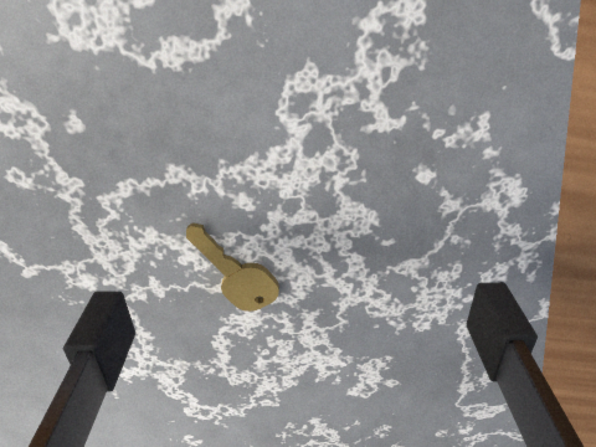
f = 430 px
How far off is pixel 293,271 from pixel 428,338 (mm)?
73 mm.
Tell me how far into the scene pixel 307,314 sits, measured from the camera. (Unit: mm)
189 mm.
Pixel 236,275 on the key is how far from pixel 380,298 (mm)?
62 mm.
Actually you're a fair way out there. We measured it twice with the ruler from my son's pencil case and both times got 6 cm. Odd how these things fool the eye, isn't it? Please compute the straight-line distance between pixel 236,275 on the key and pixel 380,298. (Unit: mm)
60 mm.
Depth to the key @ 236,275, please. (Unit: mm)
168 mm.
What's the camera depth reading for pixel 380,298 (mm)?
179 mm.
